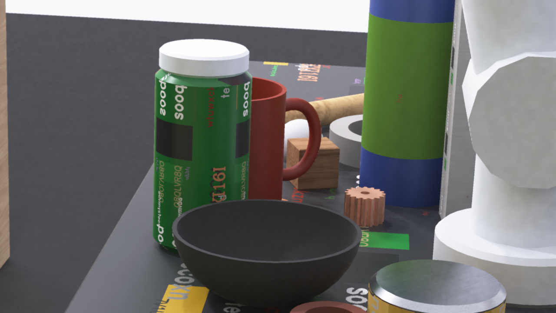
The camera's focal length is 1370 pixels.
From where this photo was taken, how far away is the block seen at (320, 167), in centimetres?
113.3 centimeters
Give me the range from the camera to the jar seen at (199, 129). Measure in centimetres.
94.3 centimeters
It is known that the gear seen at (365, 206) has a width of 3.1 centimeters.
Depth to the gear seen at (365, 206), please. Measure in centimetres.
105.6 centimeters
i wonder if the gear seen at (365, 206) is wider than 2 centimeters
yes
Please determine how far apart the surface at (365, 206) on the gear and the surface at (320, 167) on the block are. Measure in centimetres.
9.7 centimeters
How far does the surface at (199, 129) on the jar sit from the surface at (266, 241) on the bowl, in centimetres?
9.2 centimeters
